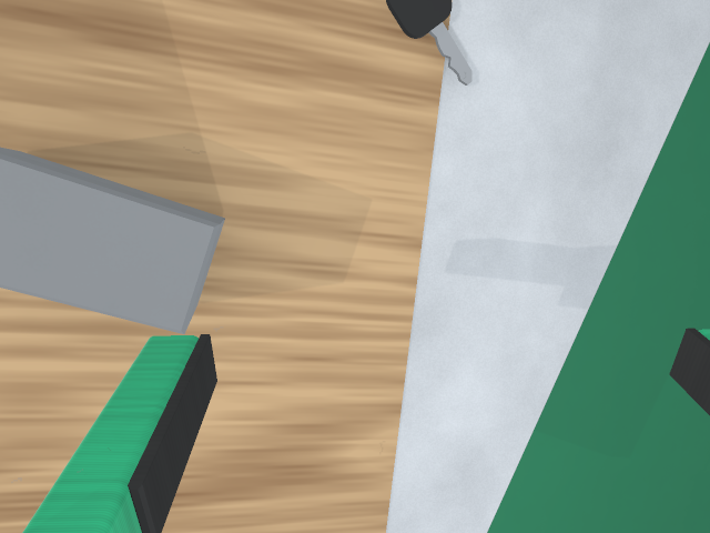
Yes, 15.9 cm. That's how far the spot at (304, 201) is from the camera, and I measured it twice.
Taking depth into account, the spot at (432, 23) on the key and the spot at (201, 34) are 7.5 cm apart.
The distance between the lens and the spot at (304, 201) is 15.9 cm.
